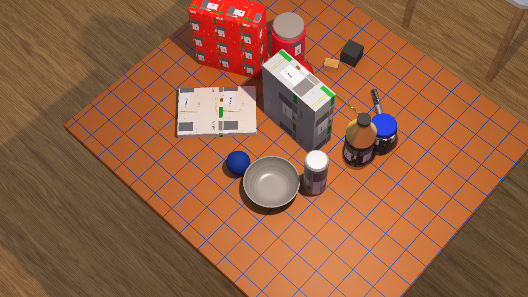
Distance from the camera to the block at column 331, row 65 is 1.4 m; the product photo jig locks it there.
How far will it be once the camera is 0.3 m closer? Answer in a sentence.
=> It works out to 1.1 m.
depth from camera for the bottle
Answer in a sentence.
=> That's 1.22 m.
